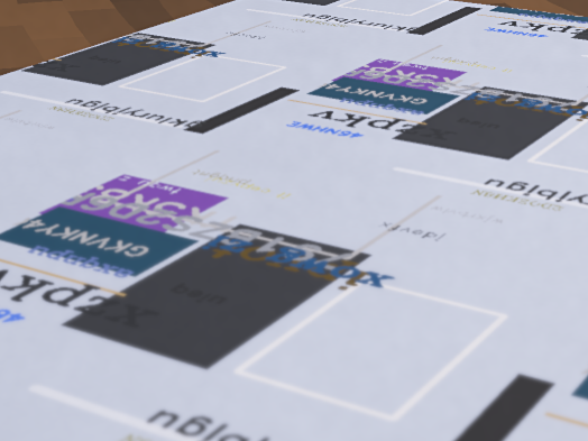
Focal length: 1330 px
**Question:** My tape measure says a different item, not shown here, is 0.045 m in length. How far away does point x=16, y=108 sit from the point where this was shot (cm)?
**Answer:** 23.5

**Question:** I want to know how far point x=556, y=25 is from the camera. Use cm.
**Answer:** 29.4

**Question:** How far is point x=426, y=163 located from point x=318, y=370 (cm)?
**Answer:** 7.1

